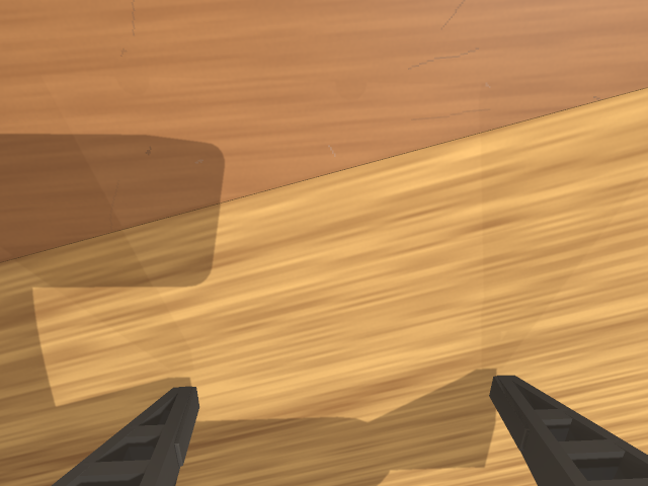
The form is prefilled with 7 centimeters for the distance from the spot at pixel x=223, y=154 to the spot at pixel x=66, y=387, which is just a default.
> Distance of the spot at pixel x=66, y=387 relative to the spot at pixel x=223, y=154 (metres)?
0.074 m.
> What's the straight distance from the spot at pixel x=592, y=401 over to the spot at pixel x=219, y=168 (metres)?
0.115 m.
